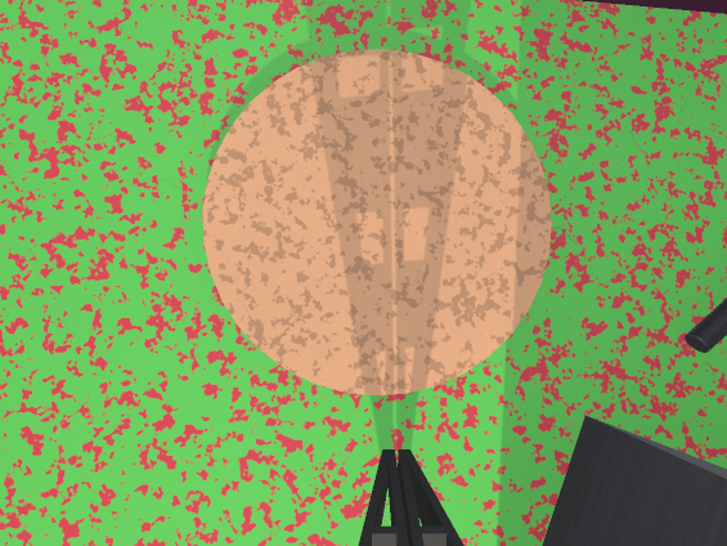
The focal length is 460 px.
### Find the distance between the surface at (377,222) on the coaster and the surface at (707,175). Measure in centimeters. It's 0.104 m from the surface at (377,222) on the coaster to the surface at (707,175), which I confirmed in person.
It comes to 10.4 cm.

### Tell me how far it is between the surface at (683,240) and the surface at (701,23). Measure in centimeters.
It comes to 7 cm.

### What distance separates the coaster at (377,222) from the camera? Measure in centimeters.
Depth: 13.3 cm.

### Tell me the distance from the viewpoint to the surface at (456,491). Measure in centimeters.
Depth: 13.4 cm.

